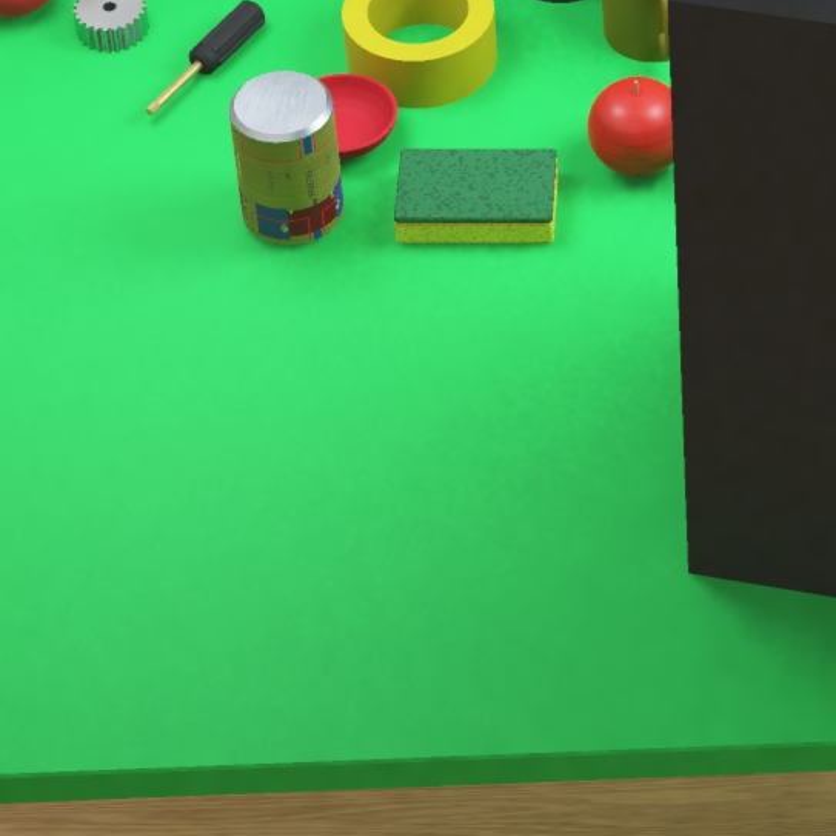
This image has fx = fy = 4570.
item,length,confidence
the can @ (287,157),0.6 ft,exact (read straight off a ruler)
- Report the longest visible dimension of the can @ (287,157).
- 0.6 ft
